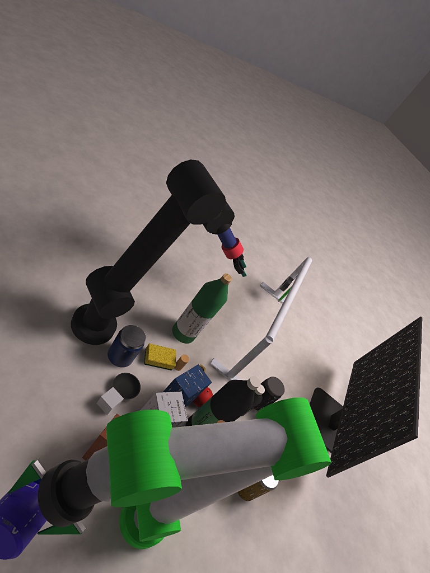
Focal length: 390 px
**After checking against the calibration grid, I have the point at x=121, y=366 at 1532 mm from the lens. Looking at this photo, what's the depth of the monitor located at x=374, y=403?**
1626 mm.

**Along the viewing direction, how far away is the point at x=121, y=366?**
1532 mm.

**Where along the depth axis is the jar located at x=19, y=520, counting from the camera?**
751 mm.

